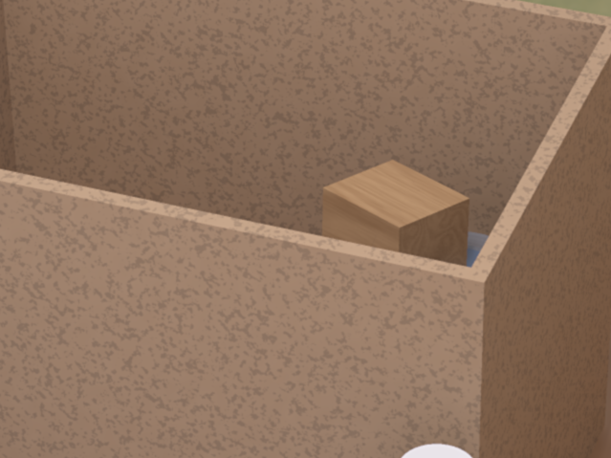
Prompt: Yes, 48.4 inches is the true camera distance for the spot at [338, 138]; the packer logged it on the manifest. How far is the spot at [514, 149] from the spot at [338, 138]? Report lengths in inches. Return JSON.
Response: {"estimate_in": 3}

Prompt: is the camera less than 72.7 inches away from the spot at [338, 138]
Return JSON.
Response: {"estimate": true}

